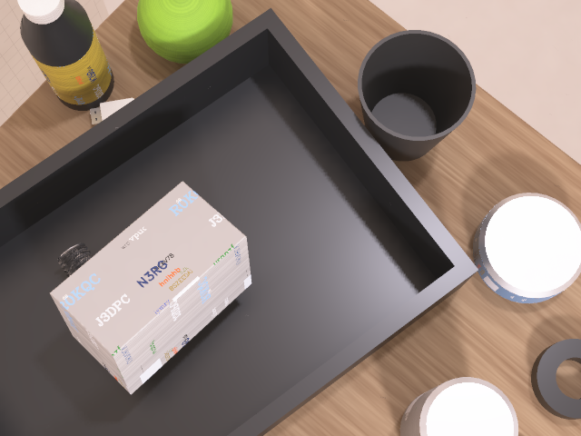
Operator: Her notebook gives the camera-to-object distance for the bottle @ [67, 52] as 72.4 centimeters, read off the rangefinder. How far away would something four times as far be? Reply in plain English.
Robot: That comes to 289.6 centimeters.
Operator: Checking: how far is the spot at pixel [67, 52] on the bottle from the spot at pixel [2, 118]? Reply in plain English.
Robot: It comes to 89.1 centimeters.
